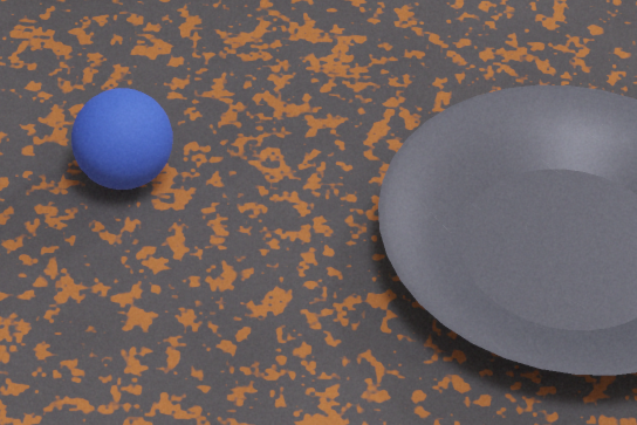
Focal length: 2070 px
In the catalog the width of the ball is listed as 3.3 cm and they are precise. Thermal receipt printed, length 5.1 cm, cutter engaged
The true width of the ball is 3.3 cm.
